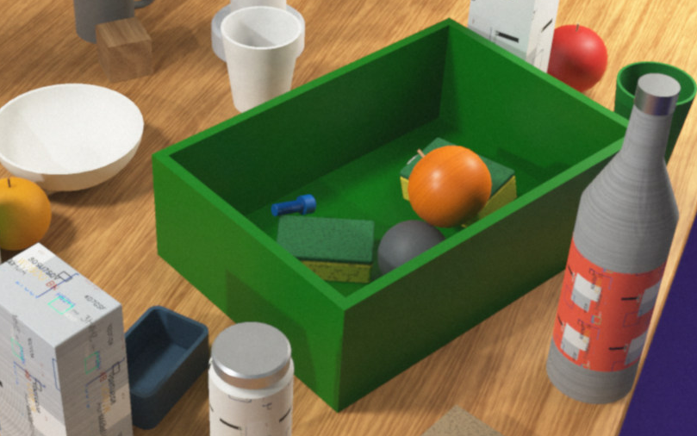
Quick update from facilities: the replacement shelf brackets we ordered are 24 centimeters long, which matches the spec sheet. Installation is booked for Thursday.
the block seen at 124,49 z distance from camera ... 145.4 centimeters
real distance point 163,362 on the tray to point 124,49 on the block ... 44.8 centimeters
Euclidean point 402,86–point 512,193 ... 17.9 centimeters
